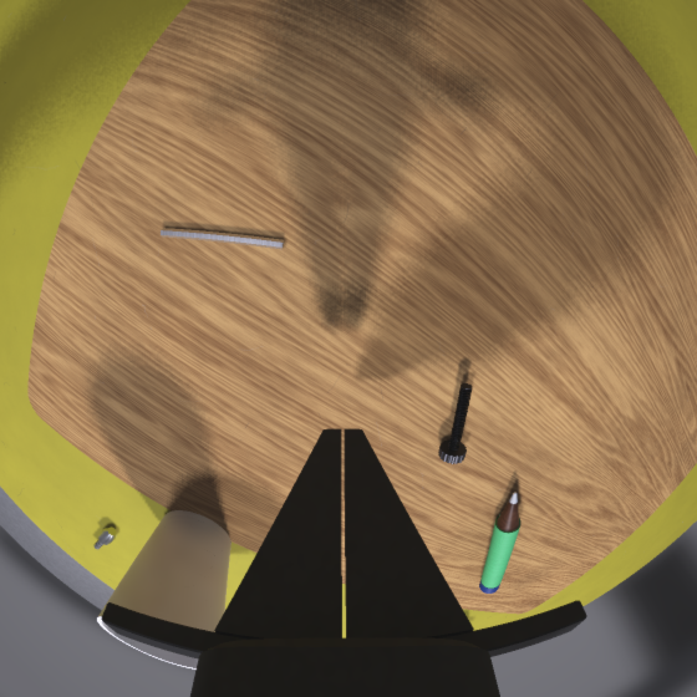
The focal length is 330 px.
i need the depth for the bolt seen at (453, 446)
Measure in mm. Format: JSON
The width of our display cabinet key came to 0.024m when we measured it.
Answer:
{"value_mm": 157}
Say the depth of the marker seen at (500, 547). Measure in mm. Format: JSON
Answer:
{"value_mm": 186}
